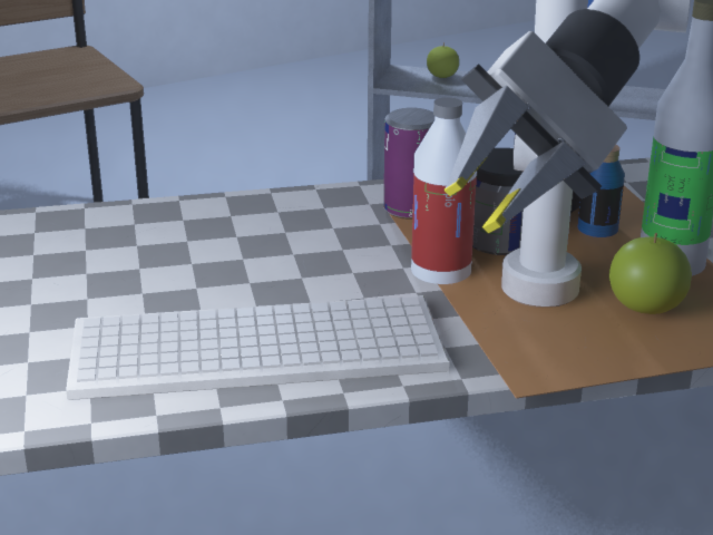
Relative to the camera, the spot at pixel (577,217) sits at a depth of 145 cm.
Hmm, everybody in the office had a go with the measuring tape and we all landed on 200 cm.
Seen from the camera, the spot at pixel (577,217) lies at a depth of 200 cm.
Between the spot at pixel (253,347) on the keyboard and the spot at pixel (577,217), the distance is 68 cm.
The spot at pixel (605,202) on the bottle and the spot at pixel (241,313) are 63 cm apart.
